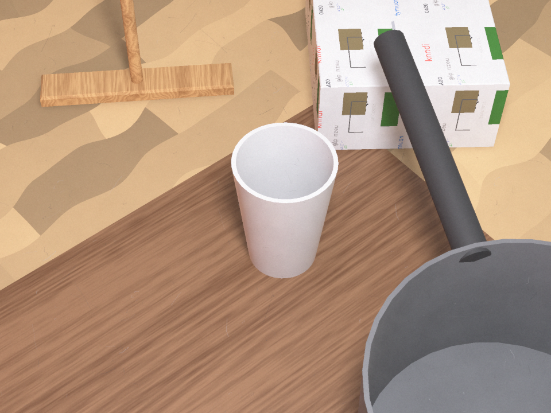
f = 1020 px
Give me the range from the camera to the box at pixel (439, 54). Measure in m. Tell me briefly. It's about 0.783 m away.
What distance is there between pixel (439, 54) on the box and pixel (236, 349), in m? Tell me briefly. 0.277 m
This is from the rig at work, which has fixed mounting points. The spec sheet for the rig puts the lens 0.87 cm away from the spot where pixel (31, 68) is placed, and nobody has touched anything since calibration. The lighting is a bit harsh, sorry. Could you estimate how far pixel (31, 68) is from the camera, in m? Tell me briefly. I think there's been a mix-up: it looks like 0.873 m, not 0.87 cm.
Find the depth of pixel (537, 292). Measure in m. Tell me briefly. 0.651 m or so.
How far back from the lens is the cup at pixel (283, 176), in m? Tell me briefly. Roughly 0.729 m from the viewpoint.
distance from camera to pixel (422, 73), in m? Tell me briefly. About 0.77 m from the camera.
